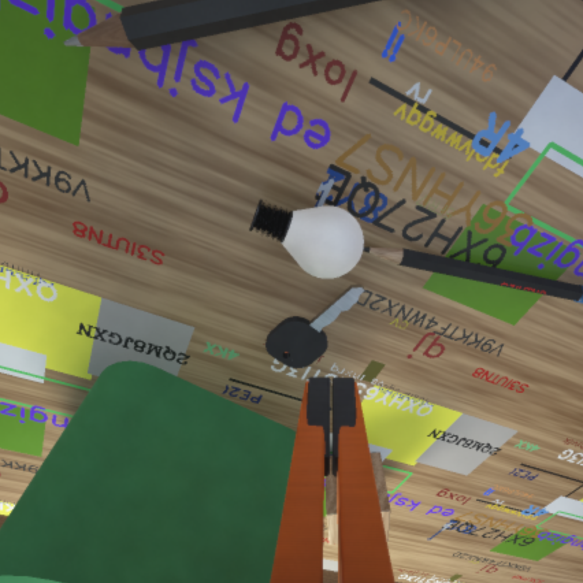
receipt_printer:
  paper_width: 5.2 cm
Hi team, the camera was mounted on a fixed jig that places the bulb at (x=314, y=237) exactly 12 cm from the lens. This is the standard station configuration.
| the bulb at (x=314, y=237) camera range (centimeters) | 12 |
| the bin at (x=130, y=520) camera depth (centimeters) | 14 |
